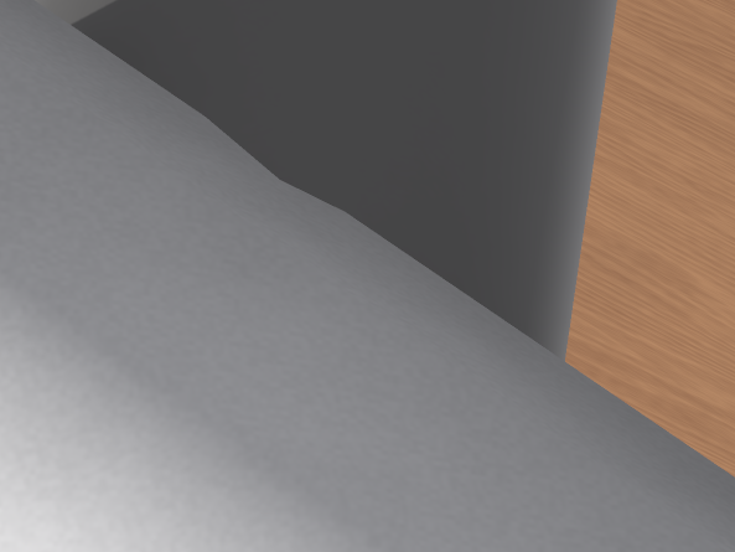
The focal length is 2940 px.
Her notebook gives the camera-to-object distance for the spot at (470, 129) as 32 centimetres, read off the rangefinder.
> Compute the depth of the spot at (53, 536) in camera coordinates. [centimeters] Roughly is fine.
26 centimetres from the camera.
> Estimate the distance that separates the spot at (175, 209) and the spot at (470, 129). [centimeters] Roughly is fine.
Straight line: 5 centimetres.
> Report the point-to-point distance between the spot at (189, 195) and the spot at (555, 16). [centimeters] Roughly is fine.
8 centimetres
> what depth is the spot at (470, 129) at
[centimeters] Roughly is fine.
It's 32 centimetres away.
